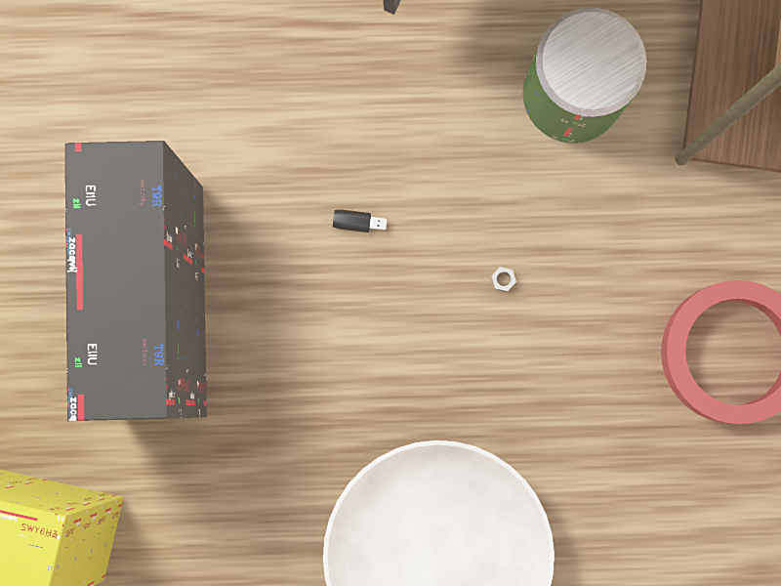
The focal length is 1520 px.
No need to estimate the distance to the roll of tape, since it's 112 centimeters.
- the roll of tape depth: 112 centimeters
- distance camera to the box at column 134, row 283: 95 centimeters
